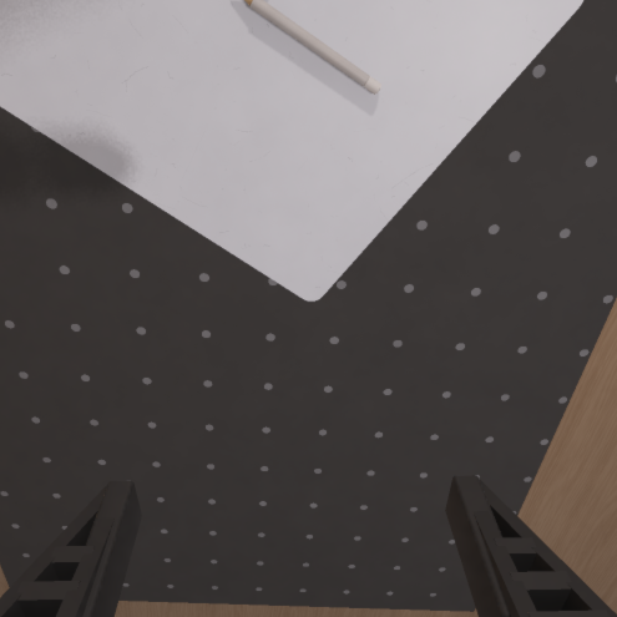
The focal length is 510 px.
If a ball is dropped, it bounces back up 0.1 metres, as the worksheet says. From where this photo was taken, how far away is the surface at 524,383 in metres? 0.508
